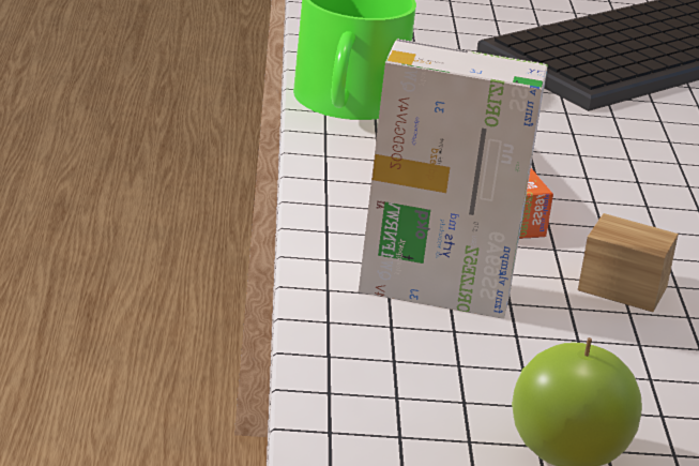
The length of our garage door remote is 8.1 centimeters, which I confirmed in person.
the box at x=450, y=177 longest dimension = 16 centimeters
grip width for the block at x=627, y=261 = 5.5 centimeters
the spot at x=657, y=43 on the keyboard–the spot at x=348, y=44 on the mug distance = 34 centimeters
